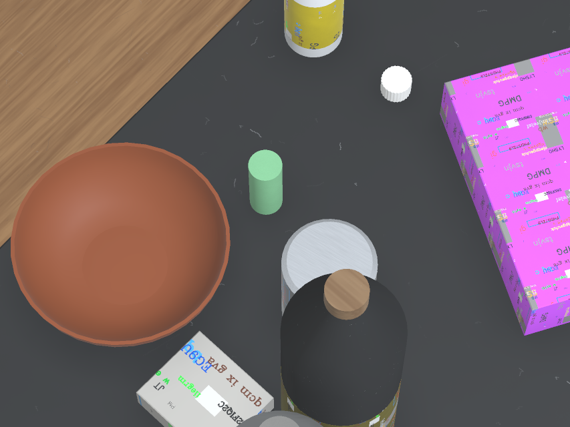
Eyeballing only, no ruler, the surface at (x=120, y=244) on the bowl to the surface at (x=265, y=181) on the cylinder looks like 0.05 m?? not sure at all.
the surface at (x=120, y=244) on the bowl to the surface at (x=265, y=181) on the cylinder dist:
0.14 m
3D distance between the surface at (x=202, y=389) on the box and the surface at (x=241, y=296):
0.1 m
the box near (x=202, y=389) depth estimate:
1.61 m
